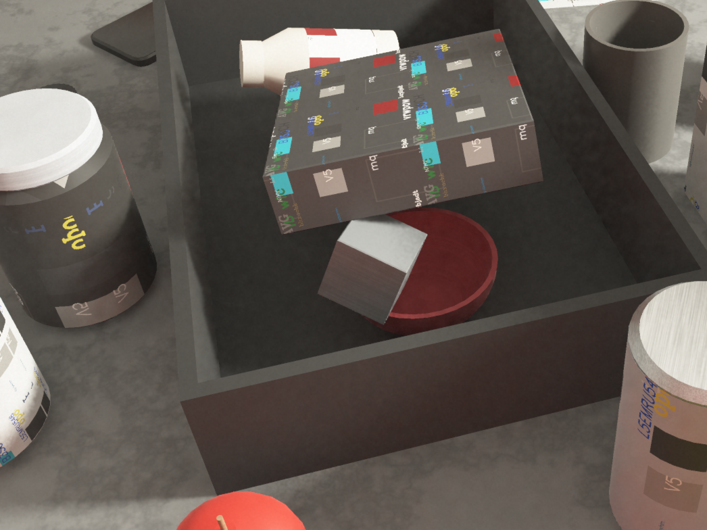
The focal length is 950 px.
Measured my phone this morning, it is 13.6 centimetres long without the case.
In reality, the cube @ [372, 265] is 3.9 centimetres wide.
